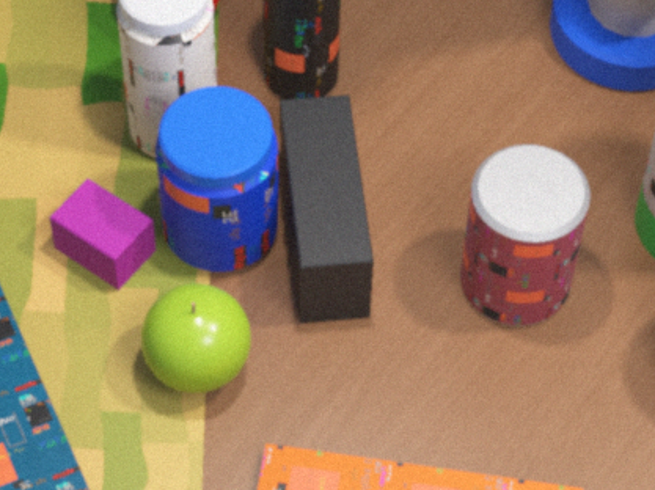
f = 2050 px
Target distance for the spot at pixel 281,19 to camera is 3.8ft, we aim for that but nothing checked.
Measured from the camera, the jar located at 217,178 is 4.2ft away.
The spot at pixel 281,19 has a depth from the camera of 4.6ft.
